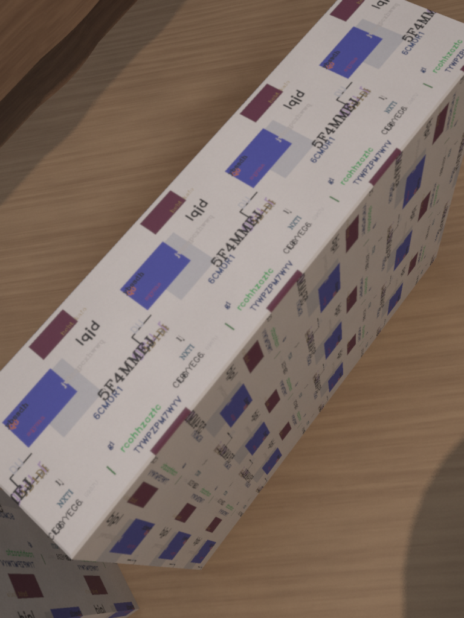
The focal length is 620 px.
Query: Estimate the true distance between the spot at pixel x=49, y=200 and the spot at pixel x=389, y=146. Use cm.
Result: roughly 28.5 cm
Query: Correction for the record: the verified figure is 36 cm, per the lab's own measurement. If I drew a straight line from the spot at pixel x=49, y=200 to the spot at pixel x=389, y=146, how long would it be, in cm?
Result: 36 cm
